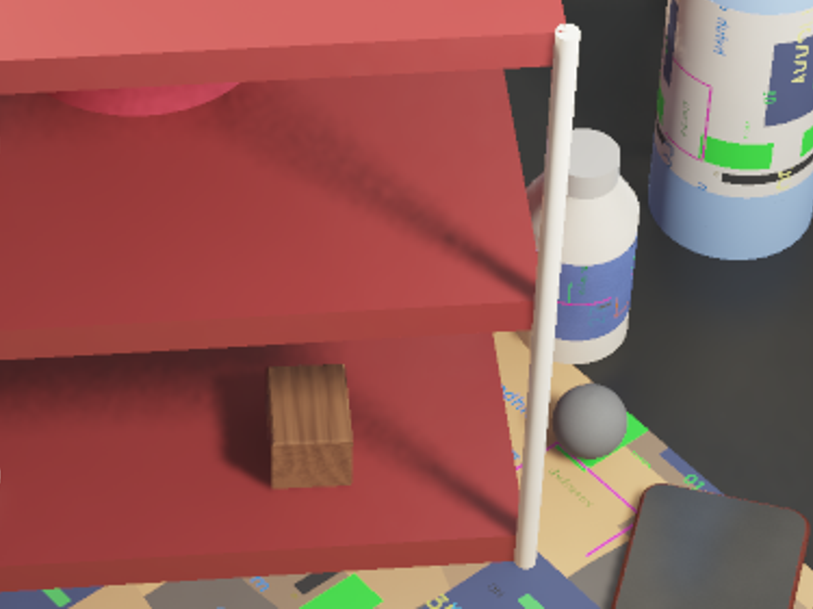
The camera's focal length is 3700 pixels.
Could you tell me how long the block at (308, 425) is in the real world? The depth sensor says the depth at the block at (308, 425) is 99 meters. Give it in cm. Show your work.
99 meters can't be right, so I'll go by the picture.
Depth ≈ 155.5 cm
Endpoints: (306, 367), (312, 486)
Span in pixels = √((312 - 306)² + (486 - 367)²) = 119 px
Physical span = depth × span in pixels / focal length = 155.5 × 119 / 3700 = 5.0 cm
